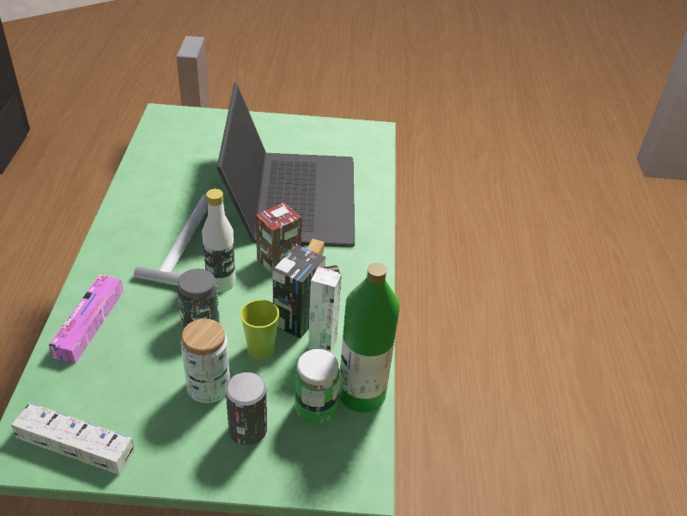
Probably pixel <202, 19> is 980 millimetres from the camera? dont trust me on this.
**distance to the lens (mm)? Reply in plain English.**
Somewhere near 4193 millimeters.

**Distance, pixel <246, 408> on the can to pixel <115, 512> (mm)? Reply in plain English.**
I'd say 1045 millimeters.

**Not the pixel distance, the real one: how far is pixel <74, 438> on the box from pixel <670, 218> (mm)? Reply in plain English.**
Roughly 2649 millimeters.

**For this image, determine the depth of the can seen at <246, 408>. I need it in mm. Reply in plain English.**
I'd say 1198 millimeters.

